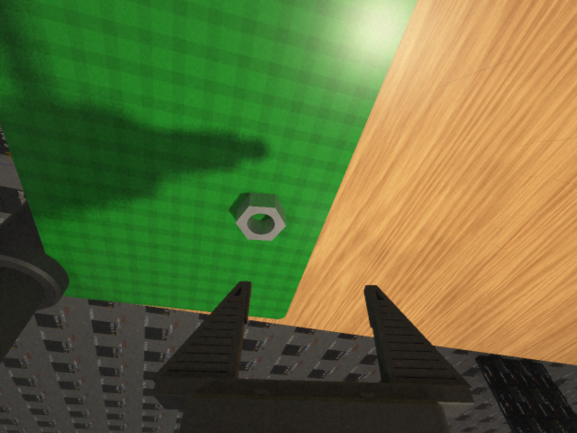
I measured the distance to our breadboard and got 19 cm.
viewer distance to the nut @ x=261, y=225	28.7 cm
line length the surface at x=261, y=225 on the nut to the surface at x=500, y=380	208 cm
